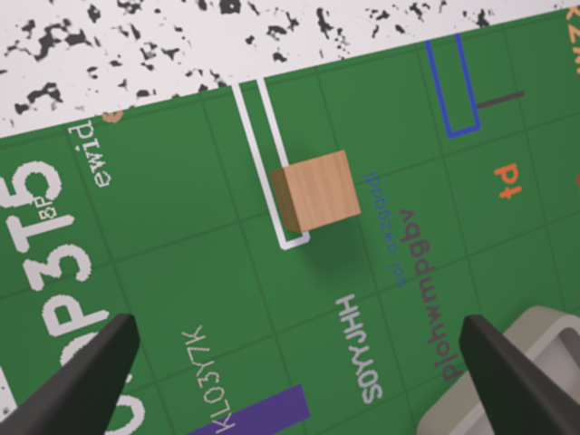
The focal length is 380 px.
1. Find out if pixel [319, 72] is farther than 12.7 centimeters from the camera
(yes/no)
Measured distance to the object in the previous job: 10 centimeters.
Yes
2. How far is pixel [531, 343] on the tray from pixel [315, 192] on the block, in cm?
Approx. 14.7 centimeters
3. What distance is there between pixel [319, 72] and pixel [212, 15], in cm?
Approx. 5.5 centimeters
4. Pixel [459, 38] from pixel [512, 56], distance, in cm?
Approx. 3.6 centimeters
